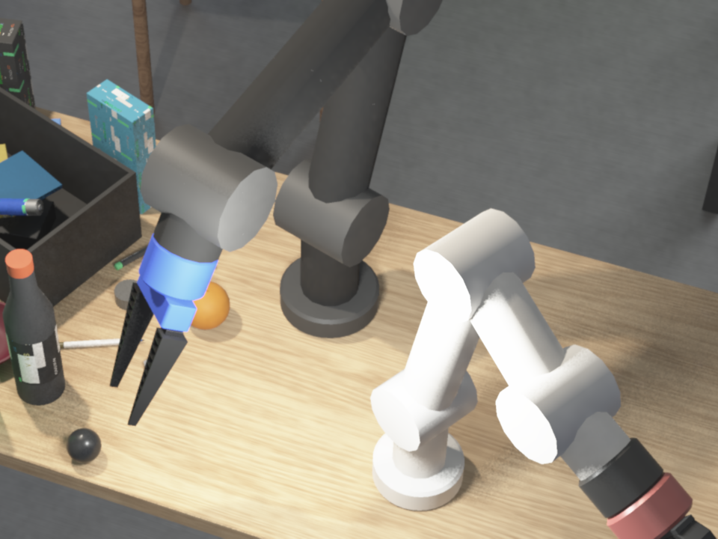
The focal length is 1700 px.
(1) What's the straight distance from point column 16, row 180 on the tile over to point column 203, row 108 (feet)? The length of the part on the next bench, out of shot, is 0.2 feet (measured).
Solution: 4.6 feet.
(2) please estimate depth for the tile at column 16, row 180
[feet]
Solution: 7.3 feet.
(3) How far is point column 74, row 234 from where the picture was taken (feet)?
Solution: 7 feet.
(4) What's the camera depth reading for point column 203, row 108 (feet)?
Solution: 11.8 feet.
